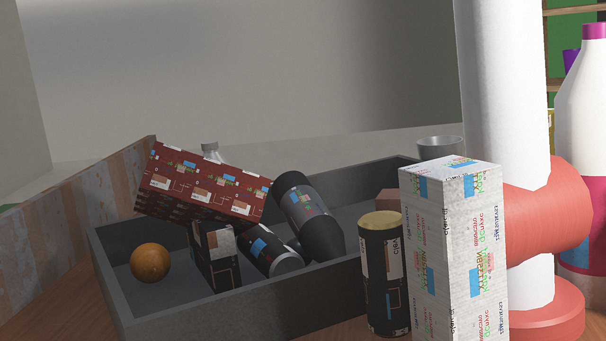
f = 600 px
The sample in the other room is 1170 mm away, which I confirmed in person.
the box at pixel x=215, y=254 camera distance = 799 mm.
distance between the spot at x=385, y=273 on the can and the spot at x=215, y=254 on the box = 259 mm.
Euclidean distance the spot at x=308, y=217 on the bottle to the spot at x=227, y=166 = 137 mm.
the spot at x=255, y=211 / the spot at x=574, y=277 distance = 386 mm.
